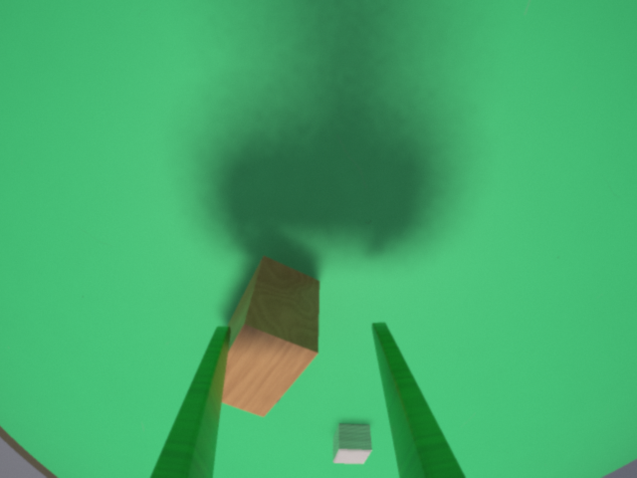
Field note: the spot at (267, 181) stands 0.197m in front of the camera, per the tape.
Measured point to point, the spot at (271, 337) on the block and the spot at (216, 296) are 0.088m apart.
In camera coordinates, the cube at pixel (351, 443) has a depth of 0.294m.
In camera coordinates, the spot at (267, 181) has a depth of 0.197m.
